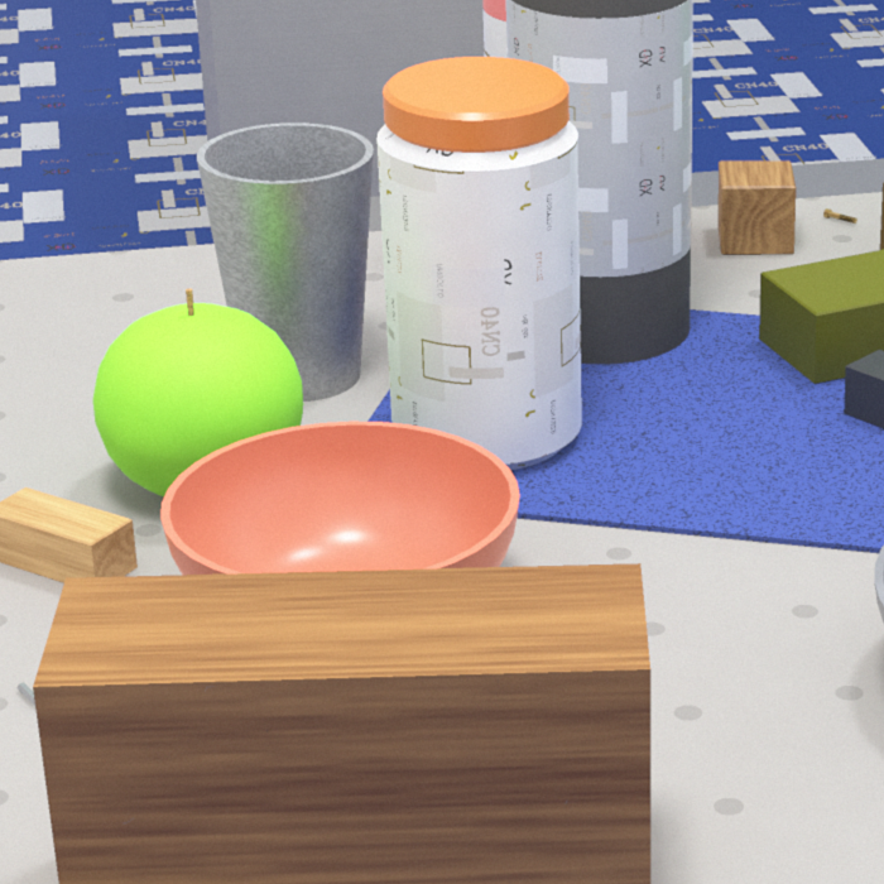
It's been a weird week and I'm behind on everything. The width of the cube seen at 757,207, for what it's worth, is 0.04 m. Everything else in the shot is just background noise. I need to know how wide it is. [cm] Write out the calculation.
Real size = 4.0 cm (as stated)
Answer: 4.0 cm
